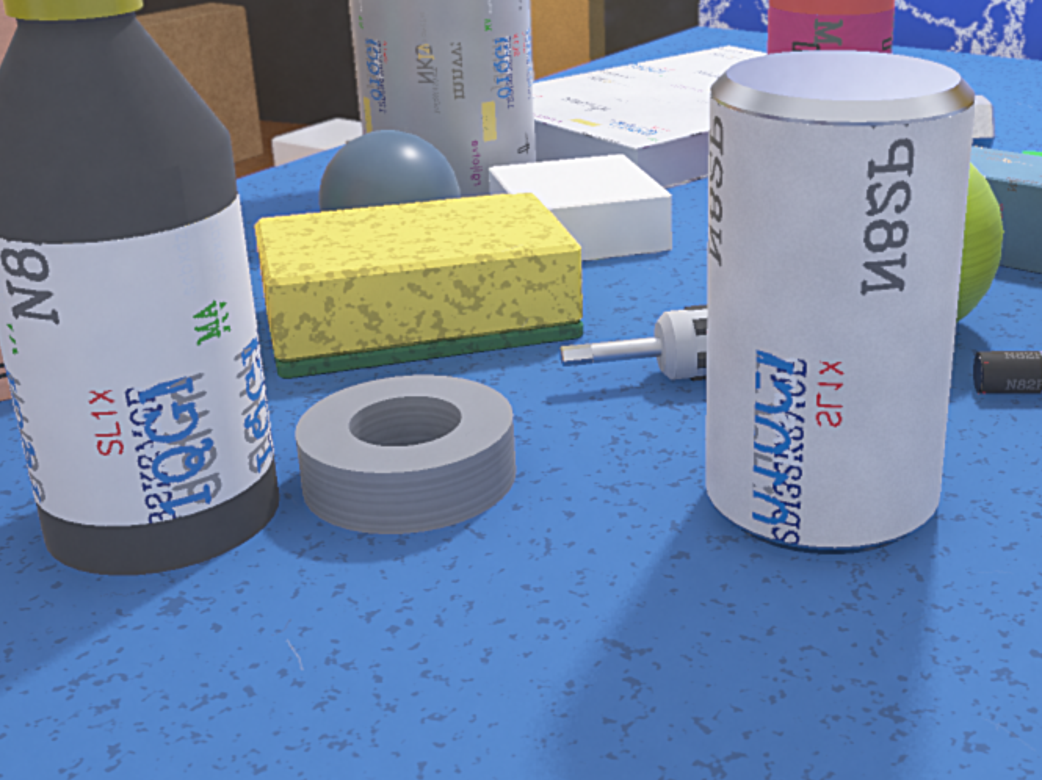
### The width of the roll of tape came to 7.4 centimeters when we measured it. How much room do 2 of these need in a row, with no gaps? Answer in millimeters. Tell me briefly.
Going by the figure you gave, it's 148 millimetres.

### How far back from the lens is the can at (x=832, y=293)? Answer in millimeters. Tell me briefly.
397 millimetres from the camera.

